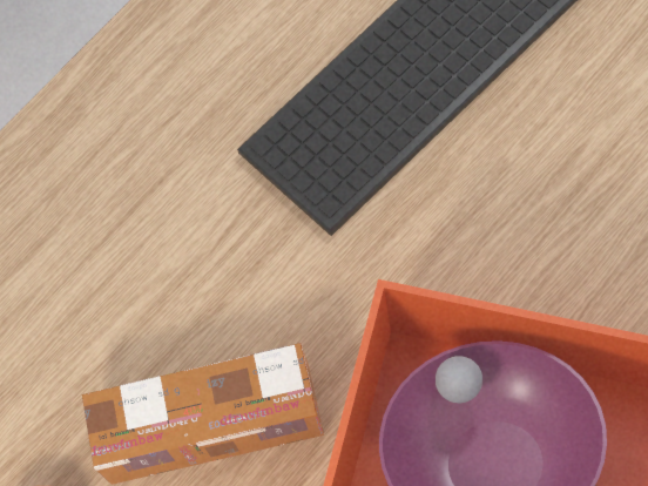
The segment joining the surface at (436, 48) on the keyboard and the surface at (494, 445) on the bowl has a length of 0.416 meters.
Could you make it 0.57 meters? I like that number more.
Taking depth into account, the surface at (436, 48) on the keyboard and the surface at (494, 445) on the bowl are 0.416 meters apart.
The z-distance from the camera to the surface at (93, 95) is 1.444 meters.
